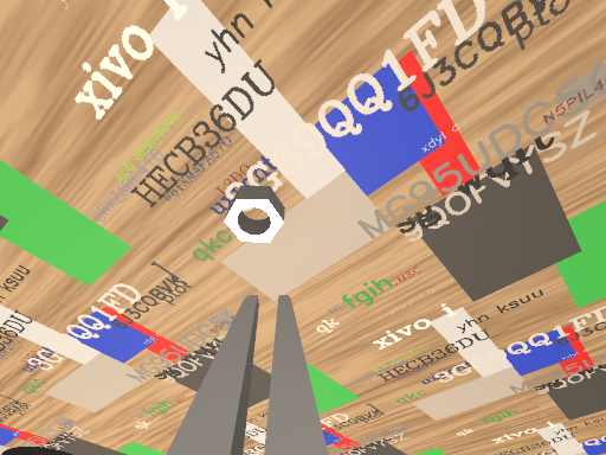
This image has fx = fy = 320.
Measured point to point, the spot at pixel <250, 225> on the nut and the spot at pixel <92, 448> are 0.35 m apart.
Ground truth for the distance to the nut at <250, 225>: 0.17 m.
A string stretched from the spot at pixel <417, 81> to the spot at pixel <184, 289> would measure 0.18 m.
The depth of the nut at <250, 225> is 0.17 m.
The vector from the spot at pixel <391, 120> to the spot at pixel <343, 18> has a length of 0.05 m.
